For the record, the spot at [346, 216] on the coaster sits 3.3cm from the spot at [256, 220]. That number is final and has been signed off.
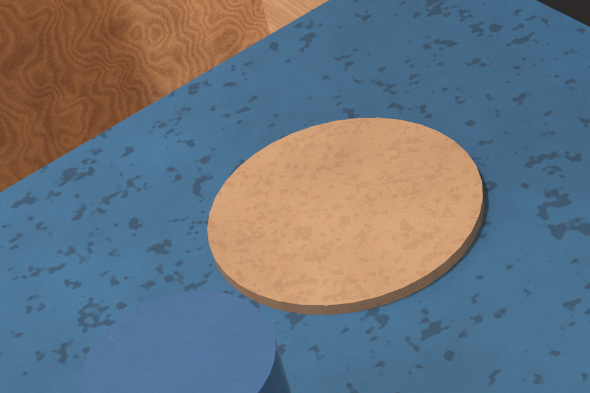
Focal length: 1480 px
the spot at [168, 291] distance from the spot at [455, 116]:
13cm
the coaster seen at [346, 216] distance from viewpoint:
52.3cm
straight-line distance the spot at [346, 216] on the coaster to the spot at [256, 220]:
3.3cm
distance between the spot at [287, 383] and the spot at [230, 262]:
25.9cm
